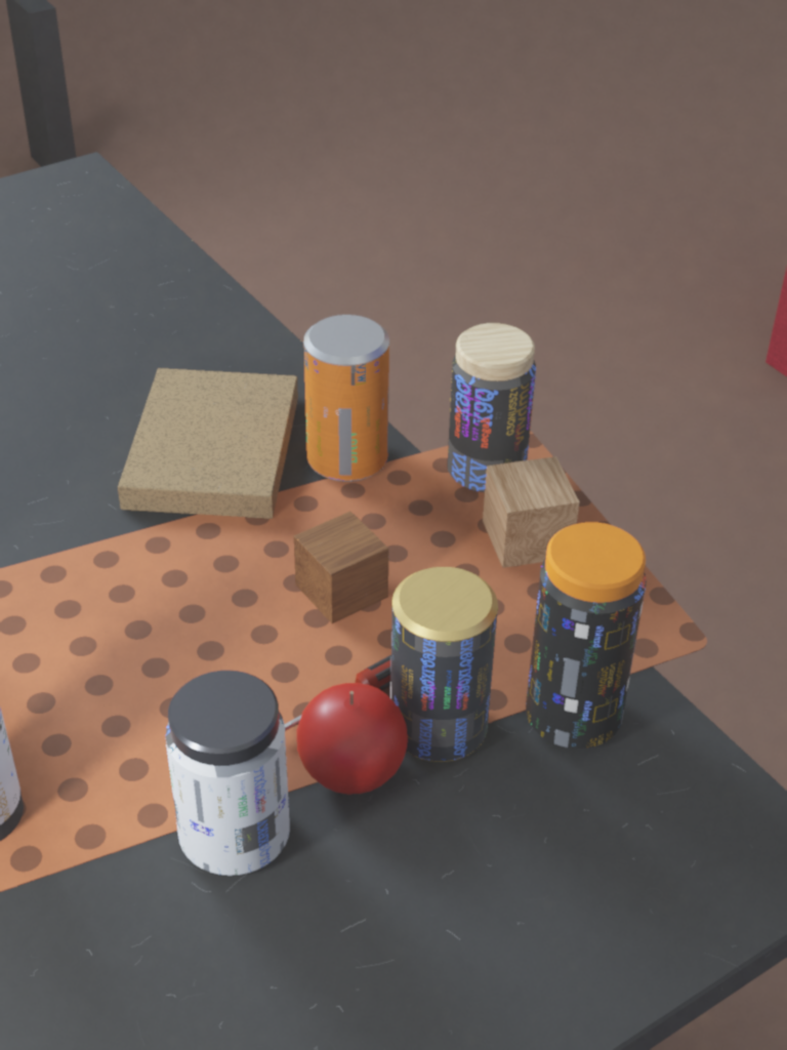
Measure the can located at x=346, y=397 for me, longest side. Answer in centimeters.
~13.3 cm
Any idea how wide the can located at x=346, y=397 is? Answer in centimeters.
~6.4 cm
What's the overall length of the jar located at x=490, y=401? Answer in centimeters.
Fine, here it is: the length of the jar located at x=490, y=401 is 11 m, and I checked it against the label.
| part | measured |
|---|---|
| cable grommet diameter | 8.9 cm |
About 11 cm, going by the photo. Is 11 m a typo?
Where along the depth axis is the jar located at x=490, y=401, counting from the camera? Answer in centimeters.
~111.9 cm
